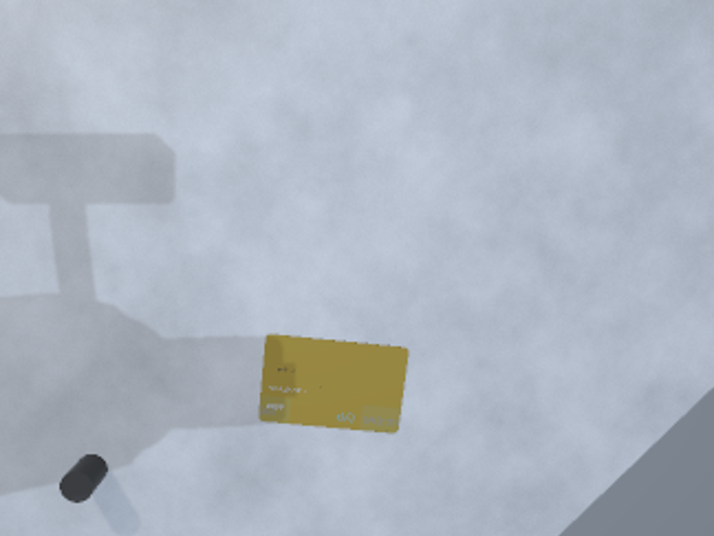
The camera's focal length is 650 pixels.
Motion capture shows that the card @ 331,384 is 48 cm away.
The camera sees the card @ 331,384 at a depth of 48 cm.
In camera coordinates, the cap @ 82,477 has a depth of 43 cm.
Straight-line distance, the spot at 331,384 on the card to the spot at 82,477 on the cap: 19 cm.
